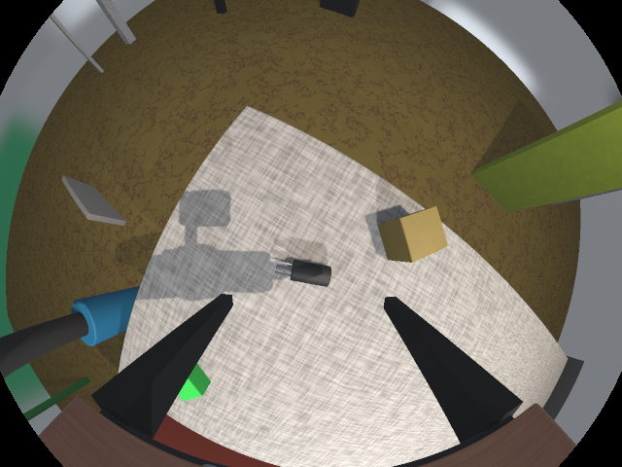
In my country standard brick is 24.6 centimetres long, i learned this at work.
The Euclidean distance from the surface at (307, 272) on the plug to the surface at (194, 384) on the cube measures 21.4 centimetres.
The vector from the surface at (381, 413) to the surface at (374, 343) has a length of 14.6 centimetres.
